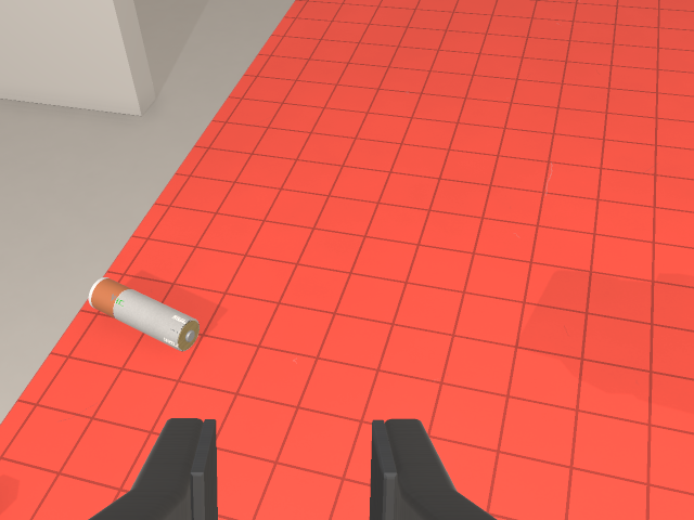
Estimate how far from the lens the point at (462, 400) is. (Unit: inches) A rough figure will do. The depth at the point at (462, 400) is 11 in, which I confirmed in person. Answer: 11 in.
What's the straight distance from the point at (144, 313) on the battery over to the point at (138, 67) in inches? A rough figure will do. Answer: 63 in.
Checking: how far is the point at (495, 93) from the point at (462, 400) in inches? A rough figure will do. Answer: 8 in.
